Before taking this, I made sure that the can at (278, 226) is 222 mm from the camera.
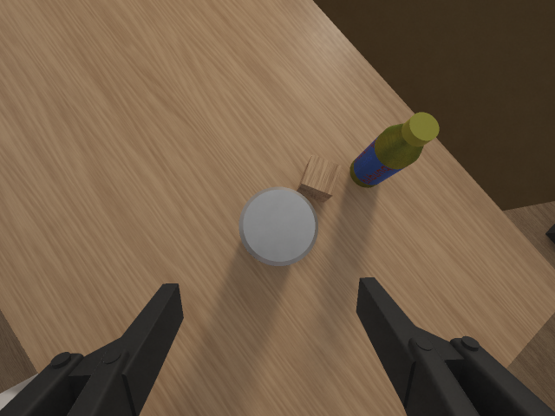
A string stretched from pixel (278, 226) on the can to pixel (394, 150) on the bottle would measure 150 mm.
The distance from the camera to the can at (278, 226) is 222 mm.
